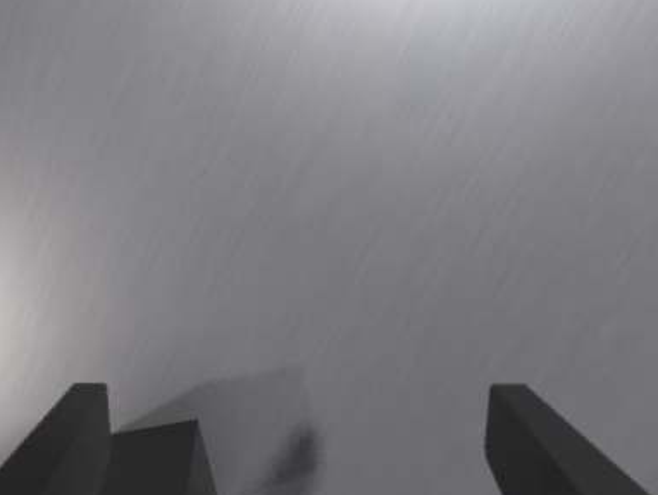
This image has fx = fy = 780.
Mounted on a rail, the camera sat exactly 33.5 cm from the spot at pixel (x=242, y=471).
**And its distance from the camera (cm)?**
33.5

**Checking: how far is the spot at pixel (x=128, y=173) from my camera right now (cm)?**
29.3

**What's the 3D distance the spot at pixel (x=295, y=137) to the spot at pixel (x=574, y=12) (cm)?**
10.8

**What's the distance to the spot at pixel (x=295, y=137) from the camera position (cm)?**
29.5

